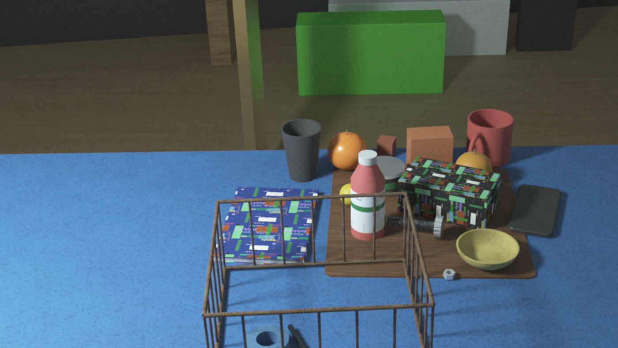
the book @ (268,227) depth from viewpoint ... 1.45 m.
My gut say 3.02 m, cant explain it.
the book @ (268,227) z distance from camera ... 1.45 m.
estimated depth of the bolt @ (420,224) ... 1.42 m.
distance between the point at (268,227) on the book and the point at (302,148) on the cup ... 0.18 m.
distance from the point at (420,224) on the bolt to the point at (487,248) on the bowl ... 0.12 m.
